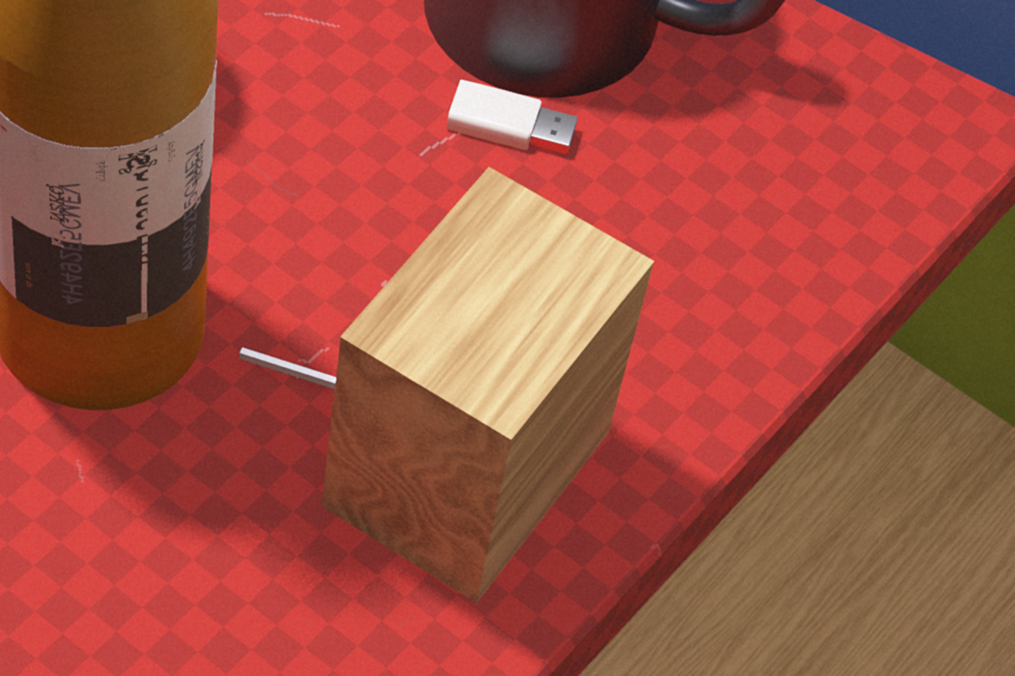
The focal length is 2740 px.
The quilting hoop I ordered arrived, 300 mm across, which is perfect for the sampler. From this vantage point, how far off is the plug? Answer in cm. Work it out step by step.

Physical span ≈ 1.6 cm
Endpoints: (506, 144), (519, 94)
Span in pixels = √((519 − 506)² + (144 − 94)²) = 52 px
Depth = focal length × physical span / span in pixels = 2740 × 1.6 / 52 = 84.3 cm
